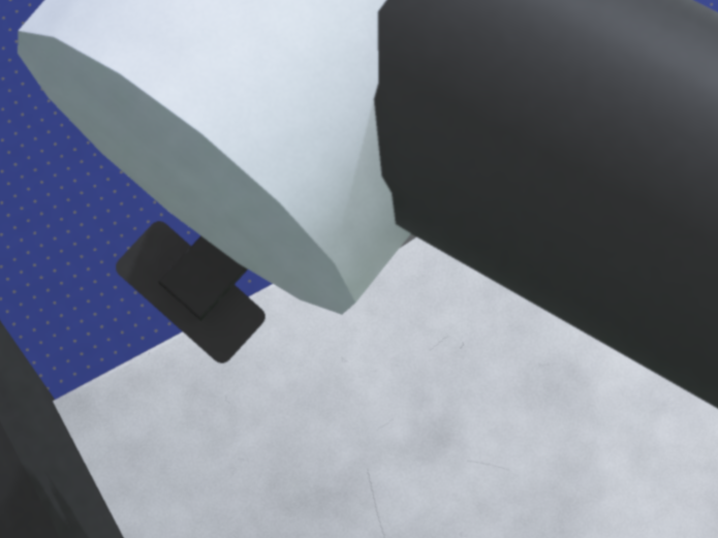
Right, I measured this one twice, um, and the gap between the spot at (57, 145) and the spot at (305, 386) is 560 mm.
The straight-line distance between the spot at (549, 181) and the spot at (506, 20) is 28 mm.
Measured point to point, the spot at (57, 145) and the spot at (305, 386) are 560 mm apart.
